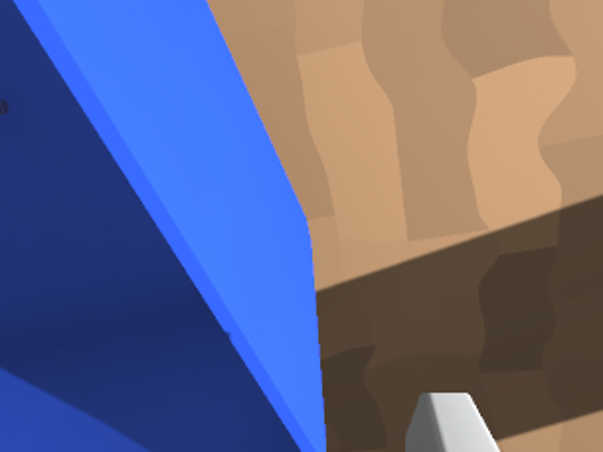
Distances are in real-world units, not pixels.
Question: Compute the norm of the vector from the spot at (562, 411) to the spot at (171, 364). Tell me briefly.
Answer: Looks like 157 millimeters.

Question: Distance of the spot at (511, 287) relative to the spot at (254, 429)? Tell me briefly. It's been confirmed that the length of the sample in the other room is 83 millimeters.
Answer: Just about 97 millimeters.

